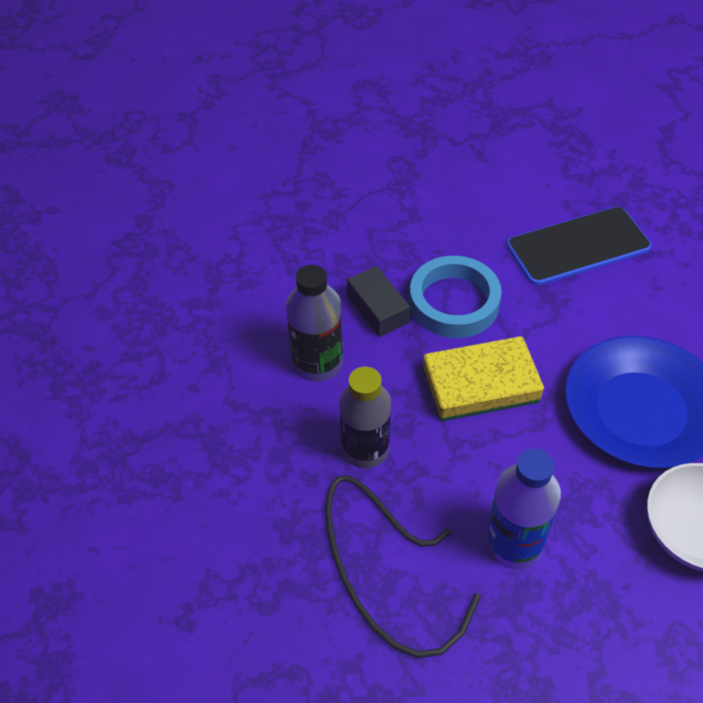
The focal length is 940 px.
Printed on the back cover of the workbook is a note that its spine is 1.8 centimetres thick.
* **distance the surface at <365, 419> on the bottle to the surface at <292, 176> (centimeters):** 44.3
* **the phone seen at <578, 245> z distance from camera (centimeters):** 111.4
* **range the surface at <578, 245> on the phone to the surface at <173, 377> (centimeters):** 49.4
